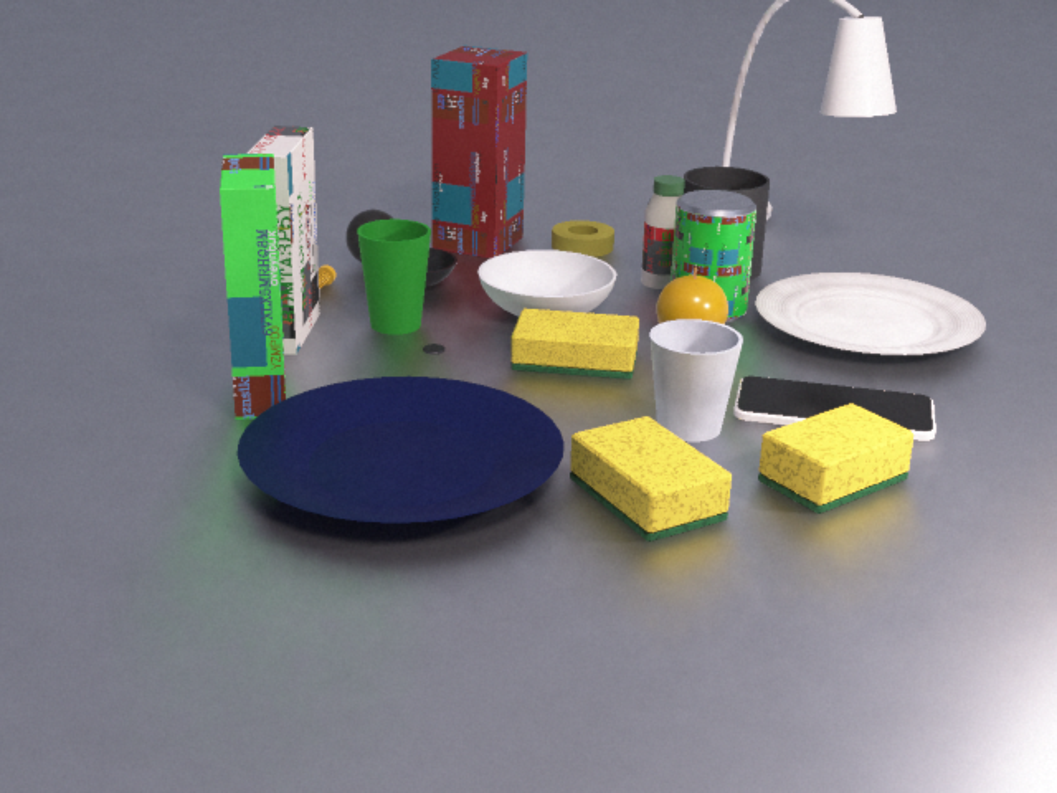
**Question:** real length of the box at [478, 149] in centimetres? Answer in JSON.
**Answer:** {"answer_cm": 21}

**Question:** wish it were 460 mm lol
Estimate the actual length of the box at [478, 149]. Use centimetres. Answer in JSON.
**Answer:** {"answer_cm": 21}

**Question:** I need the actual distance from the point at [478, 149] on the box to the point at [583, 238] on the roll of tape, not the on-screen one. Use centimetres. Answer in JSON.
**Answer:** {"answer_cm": 15}

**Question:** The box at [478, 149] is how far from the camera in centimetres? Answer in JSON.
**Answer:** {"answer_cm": 145}

